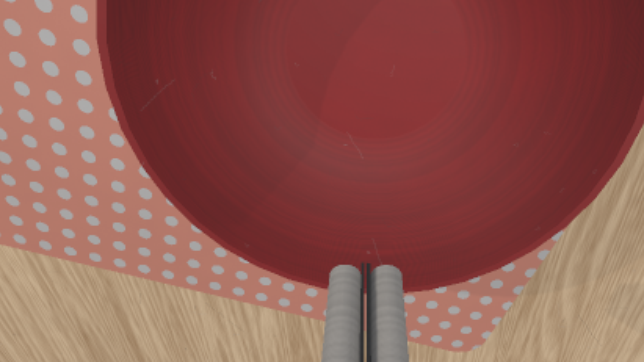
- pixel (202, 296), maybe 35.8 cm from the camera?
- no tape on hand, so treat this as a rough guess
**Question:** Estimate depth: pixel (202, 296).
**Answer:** roughly 27.9 cm

